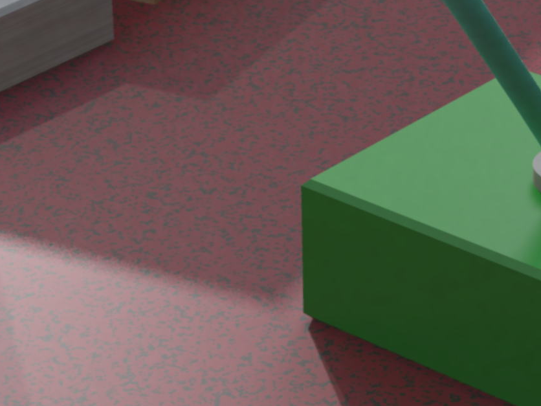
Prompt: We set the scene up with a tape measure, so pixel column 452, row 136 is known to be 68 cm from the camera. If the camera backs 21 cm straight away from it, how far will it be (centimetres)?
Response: 89 cm

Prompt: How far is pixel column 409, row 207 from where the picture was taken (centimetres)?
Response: 64.7 cm

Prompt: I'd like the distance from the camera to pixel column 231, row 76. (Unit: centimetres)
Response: 80.6 cm

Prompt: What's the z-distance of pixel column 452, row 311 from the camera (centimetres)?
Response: 64.2 cm

